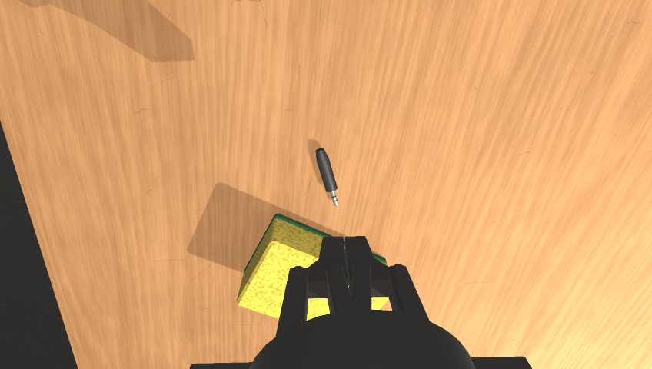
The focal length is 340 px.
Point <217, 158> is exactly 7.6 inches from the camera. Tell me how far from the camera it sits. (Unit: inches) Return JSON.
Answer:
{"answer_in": 7.6}
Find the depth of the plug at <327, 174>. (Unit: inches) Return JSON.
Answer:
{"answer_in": 7.6}
